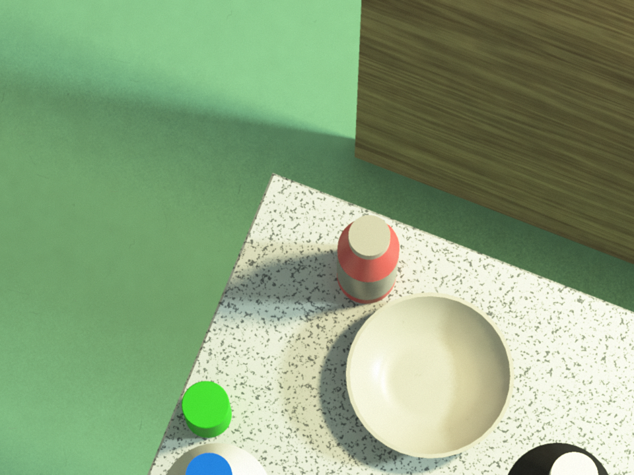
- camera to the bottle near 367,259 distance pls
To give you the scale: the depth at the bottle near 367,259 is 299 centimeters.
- Along the camera's viewing axis, the bottle near 367,259 is 299 centimeters out.
